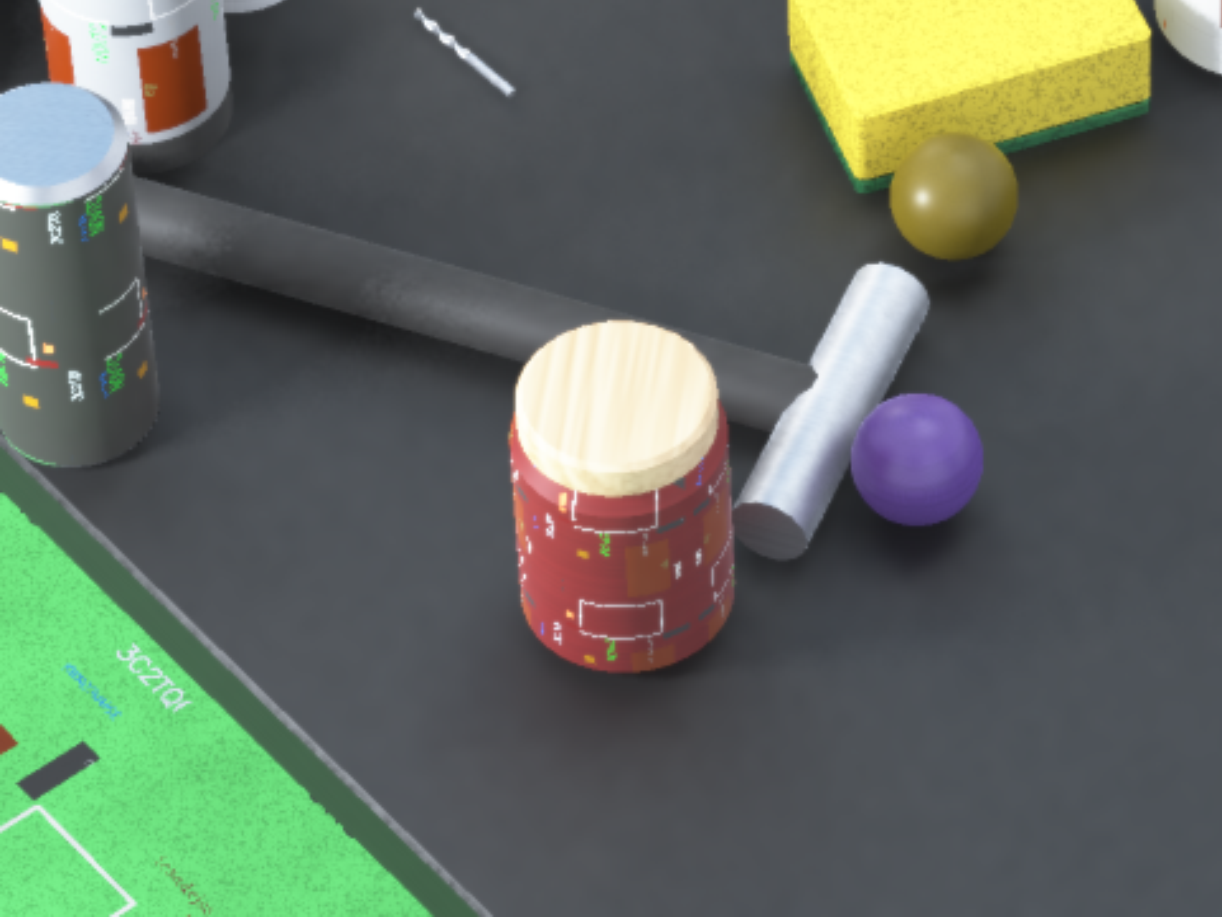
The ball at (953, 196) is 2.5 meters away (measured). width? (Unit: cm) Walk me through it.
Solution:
Depth: about 250.0 cm, as given
Edges: (890, 195), (1017, 195)
Apparent size = 1017 - 890 = 127 px
Focal length: about 8080 px
True size = depth * apparent size / focal length = 250.0 * 127 / 8080 = 3.9 cm
